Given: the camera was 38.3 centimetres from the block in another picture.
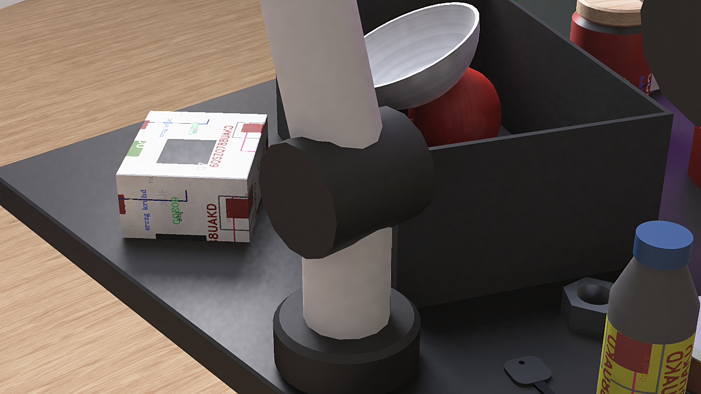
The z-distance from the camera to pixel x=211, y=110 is 108.5 centimetres.
